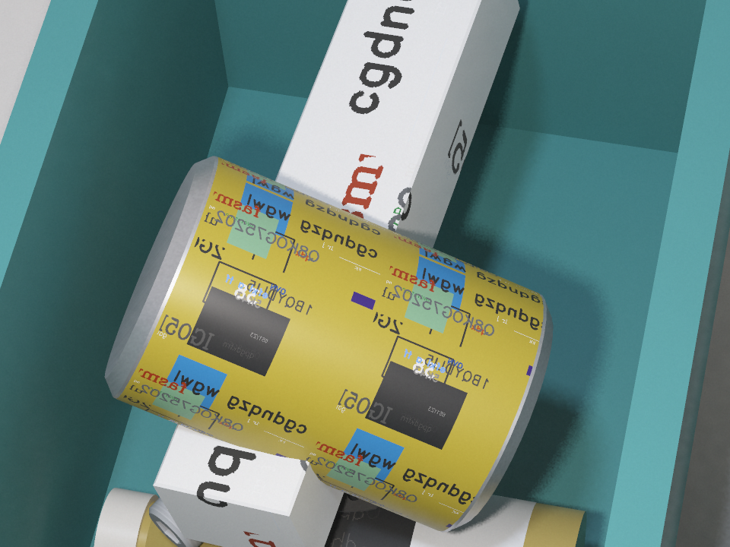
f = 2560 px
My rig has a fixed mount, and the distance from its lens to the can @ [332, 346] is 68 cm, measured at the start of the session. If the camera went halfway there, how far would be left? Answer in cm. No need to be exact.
34 cm

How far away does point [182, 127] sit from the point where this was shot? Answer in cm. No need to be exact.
85 cm

